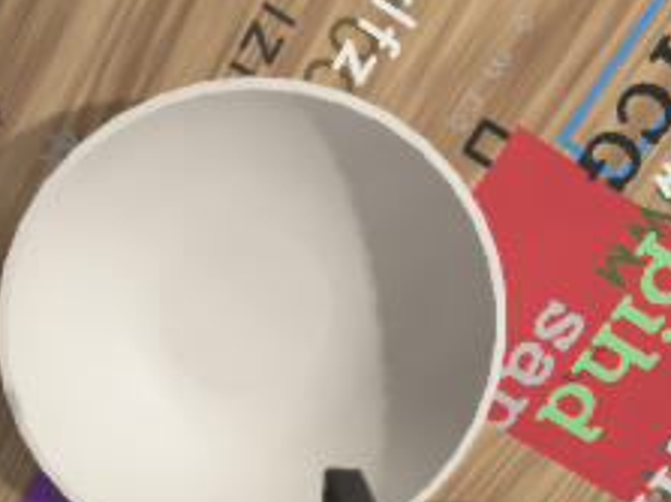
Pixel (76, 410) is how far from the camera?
259mm
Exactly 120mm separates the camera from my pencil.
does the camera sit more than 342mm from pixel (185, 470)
no
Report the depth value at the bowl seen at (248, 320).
285mm
